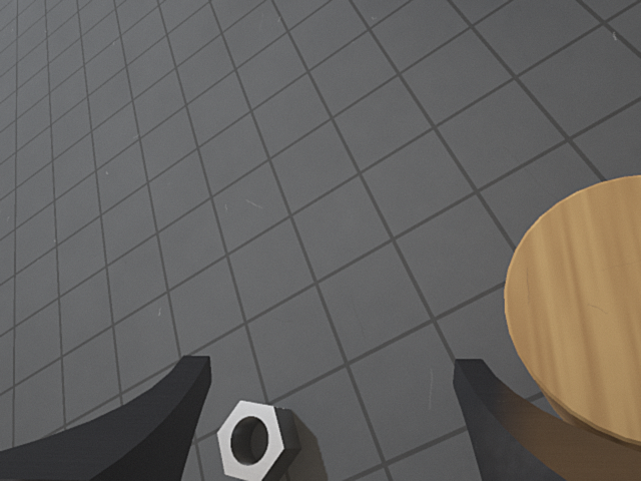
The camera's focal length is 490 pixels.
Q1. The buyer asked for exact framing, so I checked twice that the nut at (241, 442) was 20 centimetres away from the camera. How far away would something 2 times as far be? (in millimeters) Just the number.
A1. 400

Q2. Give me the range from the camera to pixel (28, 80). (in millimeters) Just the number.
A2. 429

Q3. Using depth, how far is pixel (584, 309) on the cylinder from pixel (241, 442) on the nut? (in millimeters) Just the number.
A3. 152

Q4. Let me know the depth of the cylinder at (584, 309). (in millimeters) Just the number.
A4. 93

